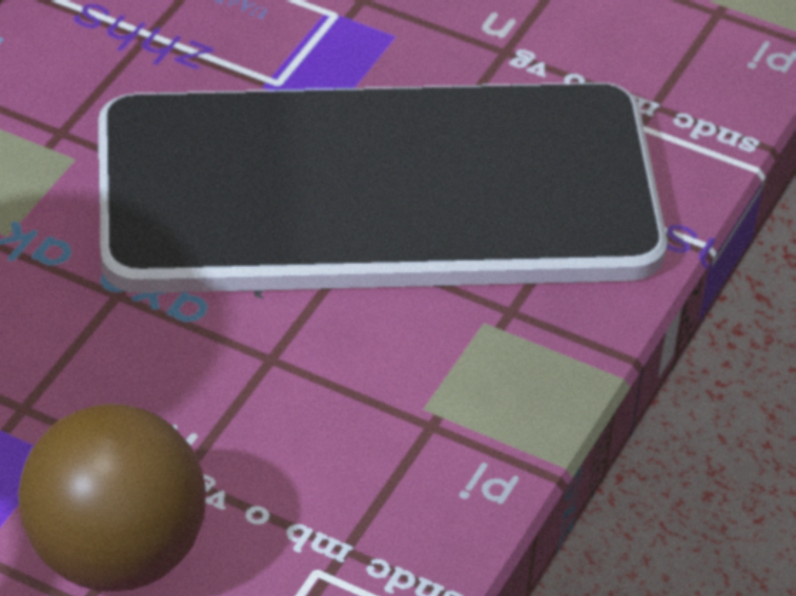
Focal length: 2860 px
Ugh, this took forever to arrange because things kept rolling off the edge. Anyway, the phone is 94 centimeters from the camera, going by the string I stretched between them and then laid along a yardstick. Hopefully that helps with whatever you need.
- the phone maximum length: 18 centimeters.
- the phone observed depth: 94 centimeters.
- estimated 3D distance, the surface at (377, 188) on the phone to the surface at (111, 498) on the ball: 19 centimeters.
